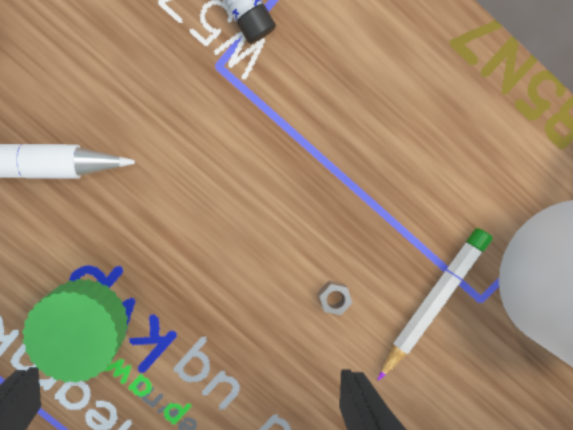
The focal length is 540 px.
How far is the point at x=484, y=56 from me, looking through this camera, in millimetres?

approximately 296 mm

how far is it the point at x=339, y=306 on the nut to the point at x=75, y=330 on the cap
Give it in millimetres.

approximately 143 mm

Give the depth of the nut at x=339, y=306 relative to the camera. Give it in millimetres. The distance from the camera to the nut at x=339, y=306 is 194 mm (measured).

194 mm

